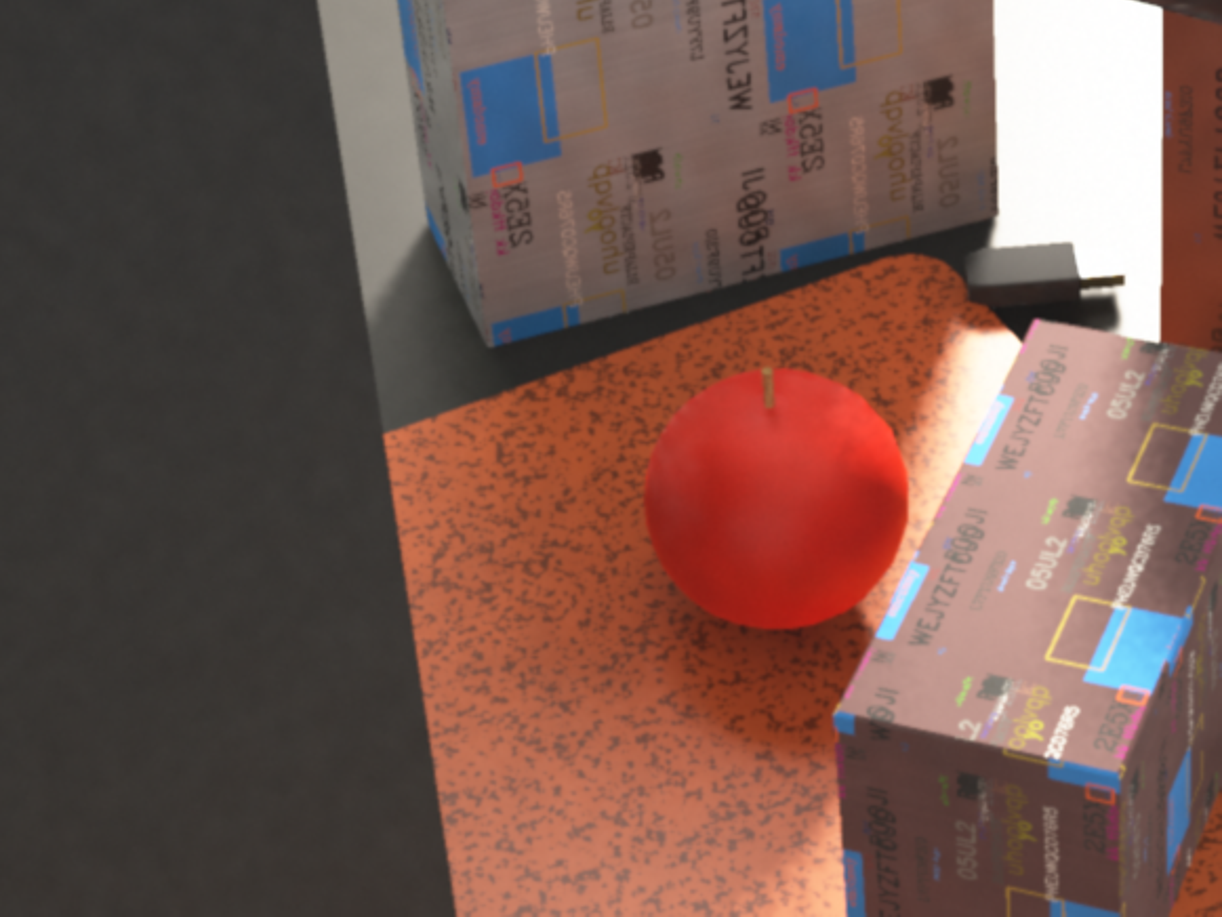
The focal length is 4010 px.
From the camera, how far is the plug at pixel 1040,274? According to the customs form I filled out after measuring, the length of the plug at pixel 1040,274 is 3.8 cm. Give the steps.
True size ≈ 3.8 cm (your figure)
Edges: (967, 279), (1124, 266)
Size in the image = √((1124 − 967)² + (279 − 266)²) = 158 px
Depth = focal length × true size ÷ size in the image = 4010 × 3.8 ÷ 158 = 96.4 cm
